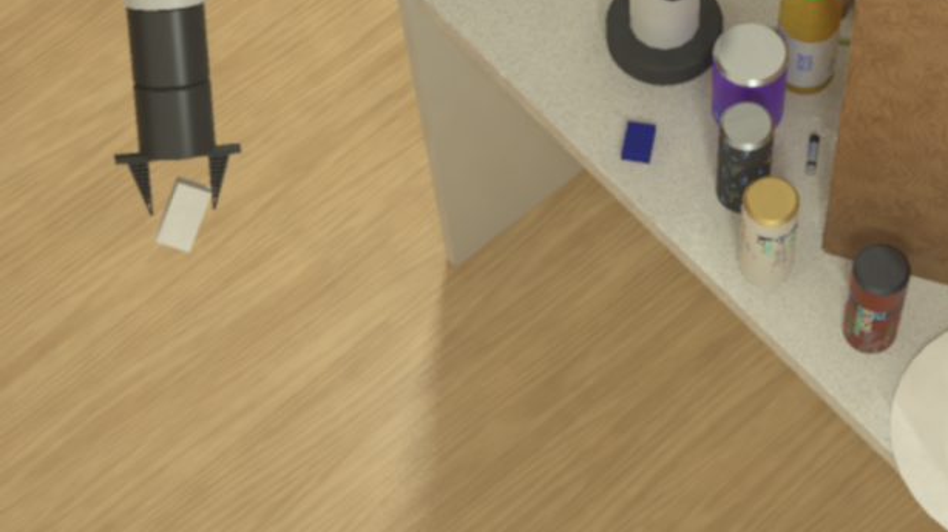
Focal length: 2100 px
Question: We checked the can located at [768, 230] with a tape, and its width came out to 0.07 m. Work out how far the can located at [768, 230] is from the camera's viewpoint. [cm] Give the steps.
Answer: True size = 7.0 cm (your figure)
Edge pixels: (741, 228), (795, 234)
Apparent size = √((795 − 741)² + (234 − 228)²) = 54 px
Distance from the camera = focal length × true size ÷ apparent size = 2100 × 7.0 ÷ 54 = 272.2 cm
